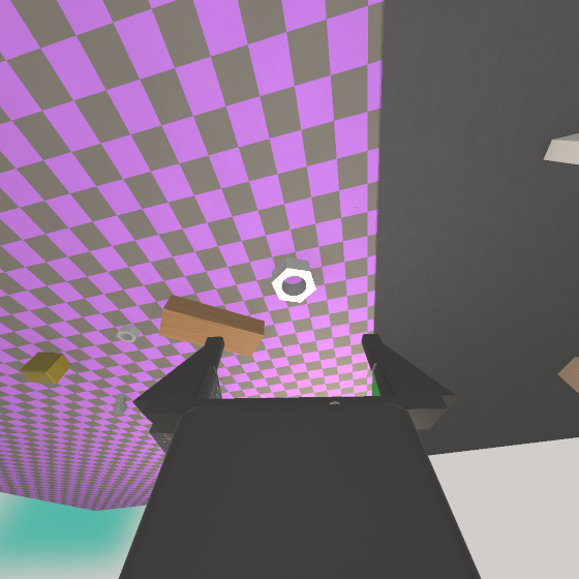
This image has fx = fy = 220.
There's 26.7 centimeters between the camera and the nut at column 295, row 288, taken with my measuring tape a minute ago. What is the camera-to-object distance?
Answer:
You said it's 26.7 centimeters.
